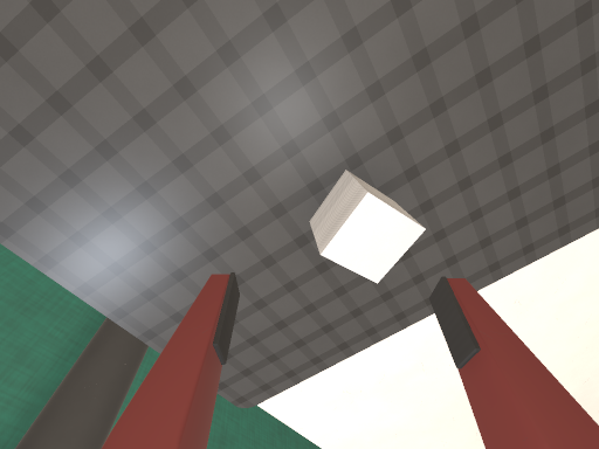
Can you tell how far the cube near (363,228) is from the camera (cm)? 13.7 centimetres
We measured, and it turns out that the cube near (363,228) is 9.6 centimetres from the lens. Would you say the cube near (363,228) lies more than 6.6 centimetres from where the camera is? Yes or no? yes
